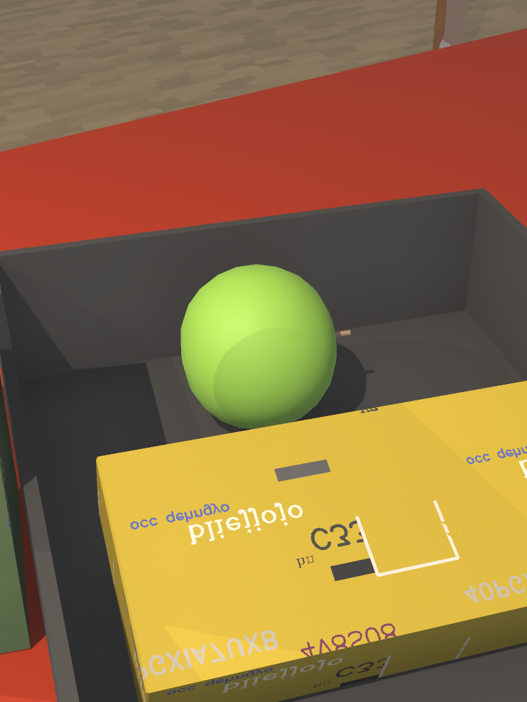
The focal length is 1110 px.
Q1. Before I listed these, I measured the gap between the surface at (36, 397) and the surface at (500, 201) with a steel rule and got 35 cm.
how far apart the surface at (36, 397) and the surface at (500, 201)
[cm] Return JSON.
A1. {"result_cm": 35}

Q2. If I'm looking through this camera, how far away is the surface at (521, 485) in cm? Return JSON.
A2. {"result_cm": 41.6}

